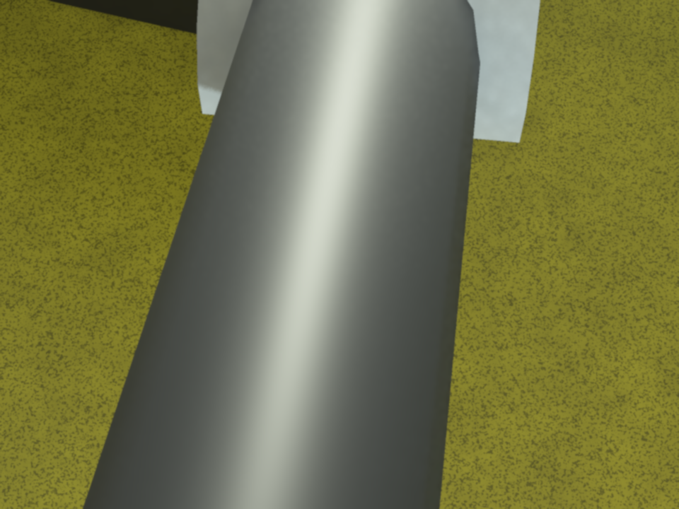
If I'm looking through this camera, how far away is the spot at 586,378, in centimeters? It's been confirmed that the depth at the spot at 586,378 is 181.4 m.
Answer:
That 181.4 m doesn't fit this picture. I'd estimate 181.4 centimeters.
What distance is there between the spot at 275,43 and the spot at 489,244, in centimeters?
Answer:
Estimated: 153.2 centimeters.
